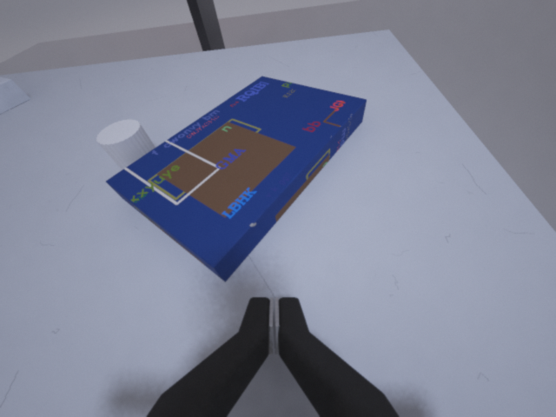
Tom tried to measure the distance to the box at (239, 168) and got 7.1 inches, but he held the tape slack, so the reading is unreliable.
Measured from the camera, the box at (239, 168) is 5.9 inches away.
